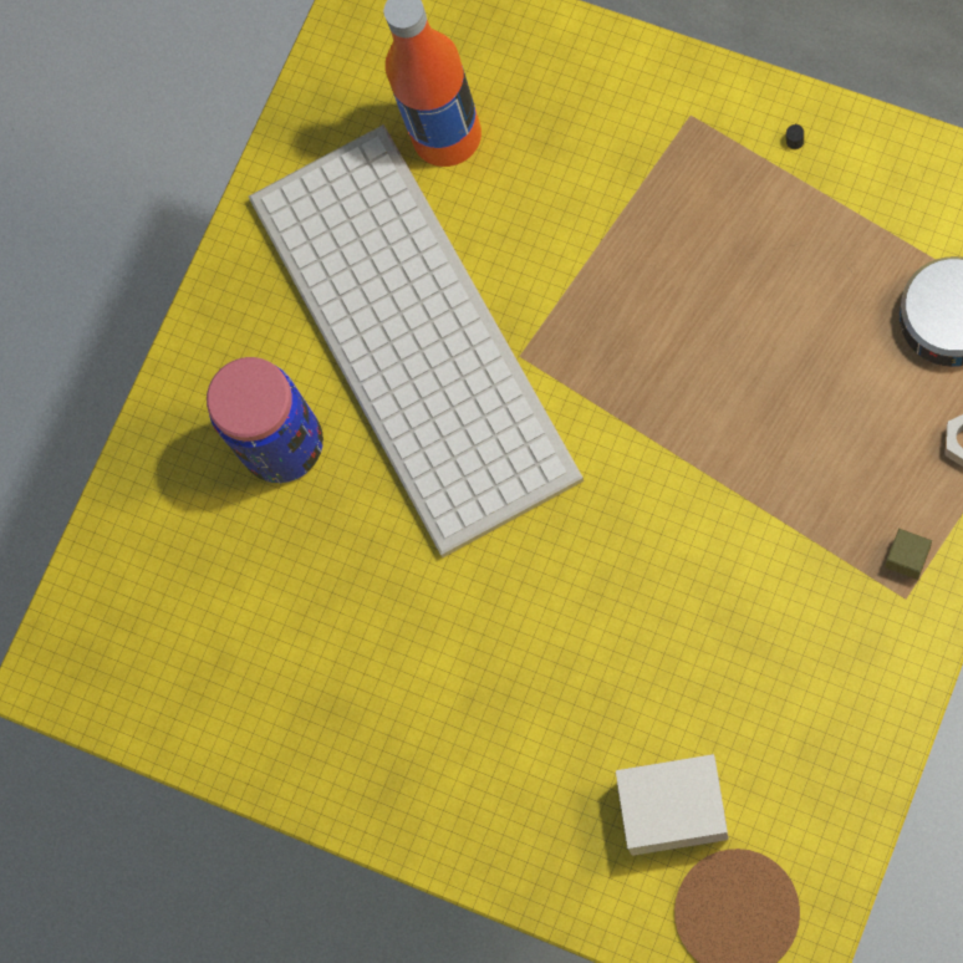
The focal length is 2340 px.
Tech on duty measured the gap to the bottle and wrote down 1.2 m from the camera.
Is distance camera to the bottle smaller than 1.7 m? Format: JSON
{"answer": true}

